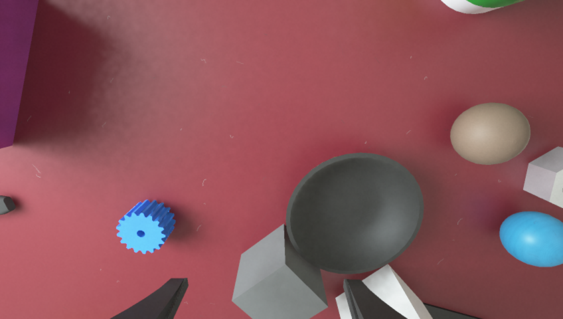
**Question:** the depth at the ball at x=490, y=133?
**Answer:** Approximately 5.8 in.

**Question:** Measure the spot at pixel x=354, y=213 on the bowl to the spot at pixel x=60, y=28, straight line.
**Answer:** Approximately 9.3 in.

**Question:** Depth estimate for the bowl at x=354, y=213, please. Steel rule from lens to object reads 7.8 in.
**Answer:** 7.8 in.

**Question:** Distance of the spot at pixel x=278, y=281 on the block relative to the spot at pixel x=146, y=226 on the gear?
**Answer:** Approximately 4 in.

